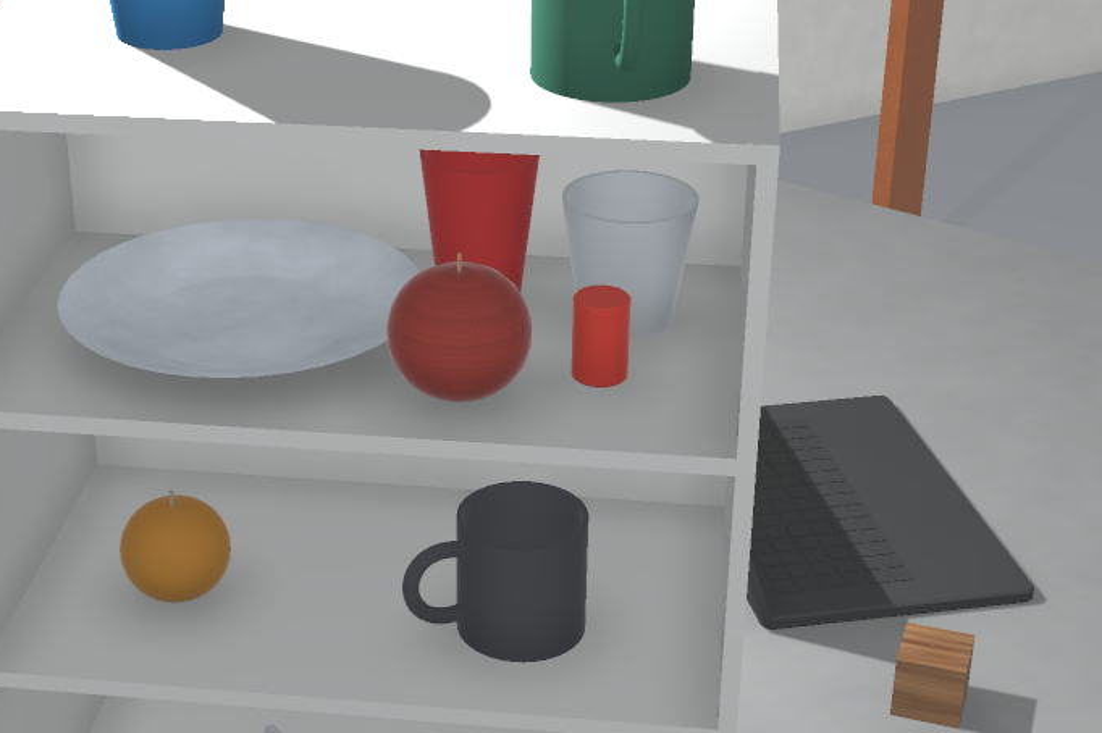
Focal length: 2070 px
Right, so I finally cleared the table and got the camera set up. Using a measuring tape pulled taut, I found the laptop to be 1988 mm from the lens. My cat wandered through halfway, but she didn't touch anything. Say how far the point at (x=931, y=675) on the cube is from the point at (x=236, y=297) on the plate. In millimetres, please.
675 mm
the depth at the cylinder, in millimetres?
1345 mm
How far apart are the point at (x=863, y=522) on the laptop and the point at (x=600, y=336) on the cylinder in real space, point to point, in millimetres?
732 mm
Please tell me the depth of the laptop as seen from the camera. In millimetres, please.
1988 mm
